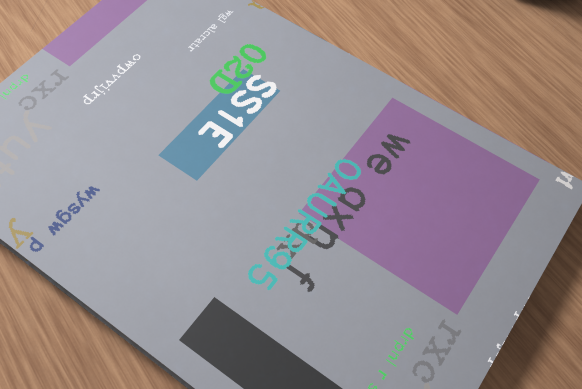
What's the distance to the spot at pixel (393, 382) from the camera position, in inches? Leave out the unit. 8.5
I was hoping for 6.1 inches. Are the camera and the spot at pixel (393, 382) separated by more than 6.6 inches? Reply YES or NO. YES
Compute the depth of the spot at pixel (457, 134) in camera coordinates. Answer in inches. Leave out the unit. 10.5
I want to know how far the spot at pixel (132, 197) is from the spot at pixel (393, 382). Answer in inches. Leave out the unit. 4.6
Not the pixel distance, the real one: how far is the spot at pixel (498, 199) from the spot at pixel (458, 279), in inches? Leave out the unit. 1.5
